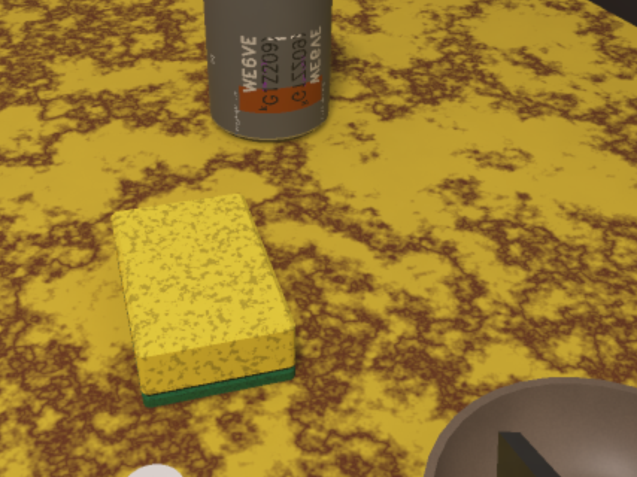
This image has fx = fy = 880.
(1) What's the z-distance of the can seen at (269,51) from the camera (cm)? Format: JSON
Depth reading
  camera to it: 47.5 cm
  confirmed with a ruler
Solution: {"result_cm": 47.5}
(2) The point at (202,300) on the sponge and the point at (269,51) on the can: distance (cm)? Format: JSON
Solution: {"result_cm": 17.5}
